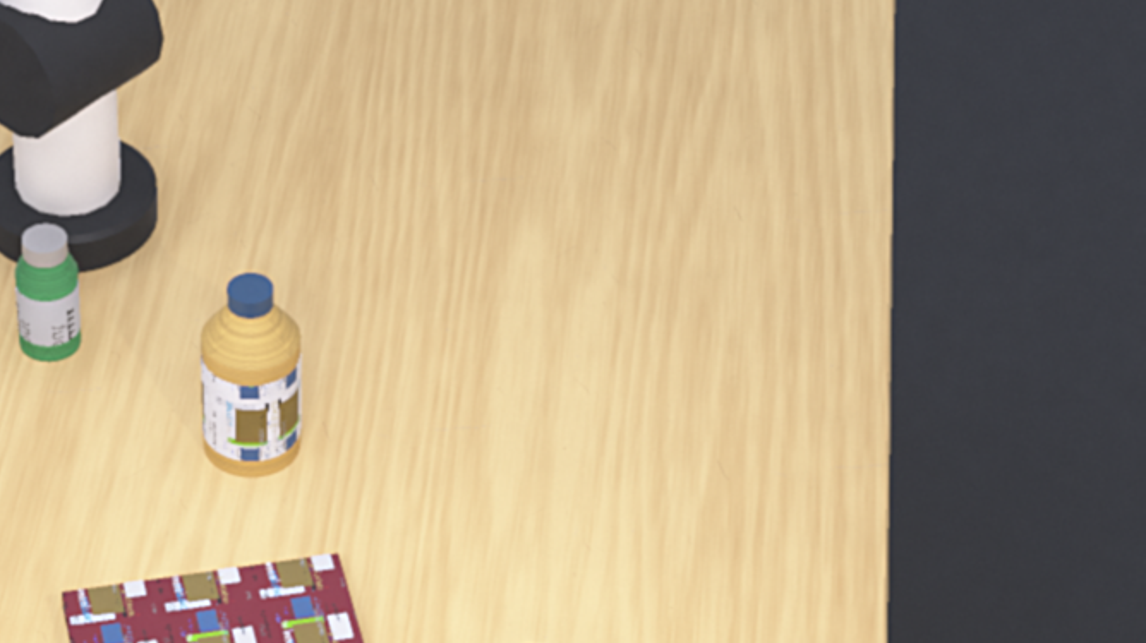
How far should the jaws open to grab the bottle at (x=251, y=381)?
roughly 0.06 meters
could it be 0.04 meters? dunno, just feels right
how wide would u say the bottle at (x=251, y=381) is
roughly 0.06 meters
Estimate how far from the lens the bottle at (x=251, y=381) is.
roughly 2.26 meters
